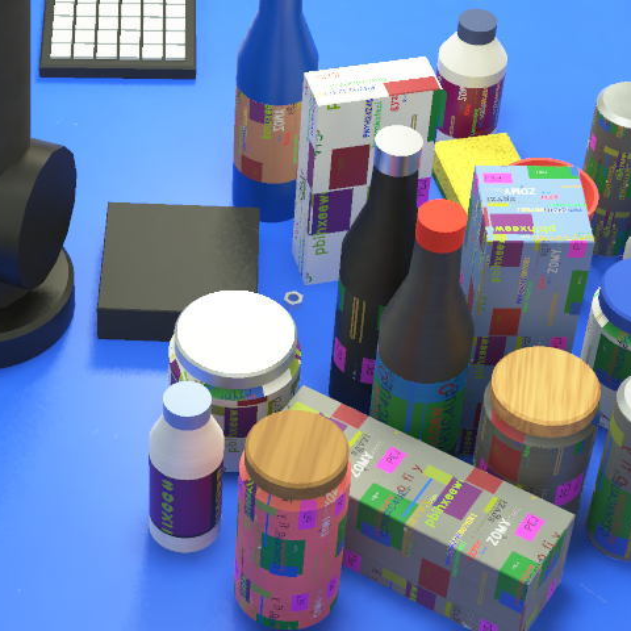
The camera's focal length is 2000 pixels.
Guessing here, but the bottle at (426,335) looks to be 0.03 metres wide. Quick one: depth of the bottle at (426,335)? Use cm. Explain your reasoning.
Actual span ≈ 5.9 cm
Edges: (382, 317), (474, 332)
Span in pixels = √((474 - 382)² + (332 - 317)²) = 93 px
Depth = focal length × actual span / span in pixels = 2000 × 5.9 / 93 = 126.9 cm
